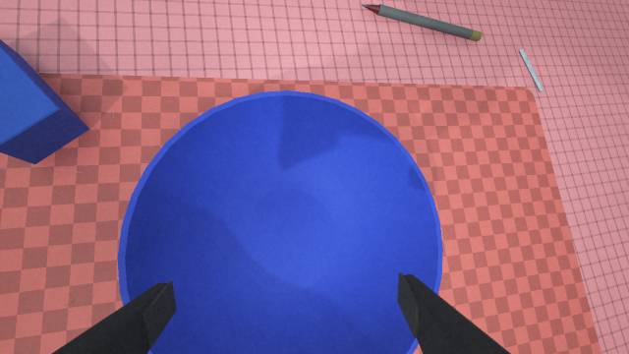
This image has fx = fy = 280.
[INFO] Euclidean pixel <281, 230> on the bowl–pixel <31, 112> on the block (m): 0.153
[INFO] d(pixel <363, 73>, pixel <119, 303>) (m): 0.239
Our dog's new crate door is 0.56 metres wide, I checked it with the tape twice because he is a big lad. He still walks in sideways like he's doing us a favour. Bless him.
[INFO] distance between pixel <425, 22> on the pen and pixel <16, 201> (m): 0.331
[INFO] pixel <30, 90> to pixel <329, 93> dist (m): 0.184
